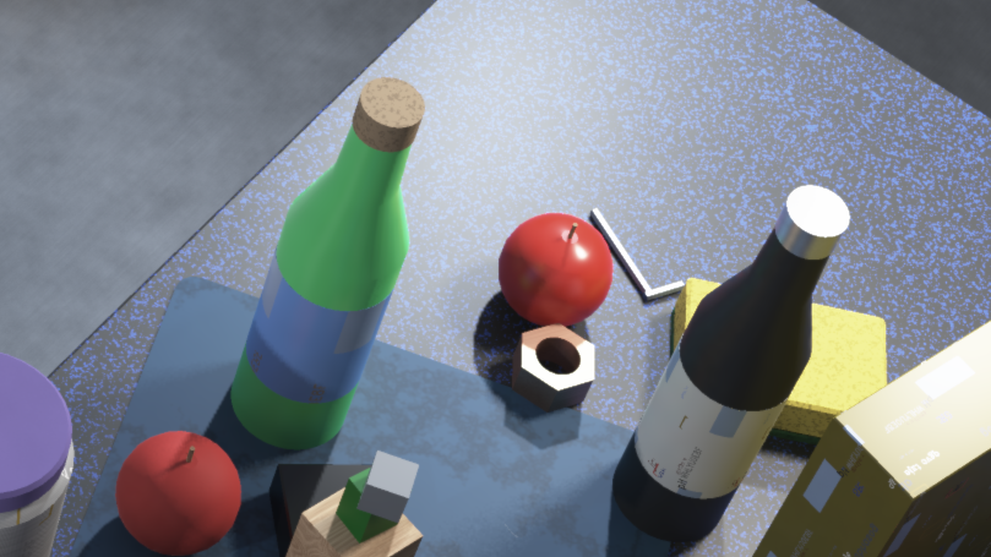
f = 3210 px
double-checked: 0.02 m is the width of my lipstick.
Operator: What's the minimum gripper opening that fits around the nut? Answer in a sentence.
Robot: The physical width of the nut comes out to 0.04 m.
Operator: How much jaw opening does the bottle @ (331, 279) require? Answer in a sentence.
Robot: The span of the bottle @ (331, 279) from edge to edge is 0.06 m.
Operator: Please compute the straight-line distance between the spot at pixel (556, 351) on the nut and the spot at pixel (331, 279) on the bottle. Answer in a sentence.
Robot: The distance from the spot at pixel (556, 351) on the nut to the spot at pixel (331, 279) on the bottle is 0.21 m.
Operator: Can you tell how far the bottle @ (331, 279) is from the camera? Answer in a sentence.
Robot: The bottle @ (331, 279) is at a depth of 1.51 m.
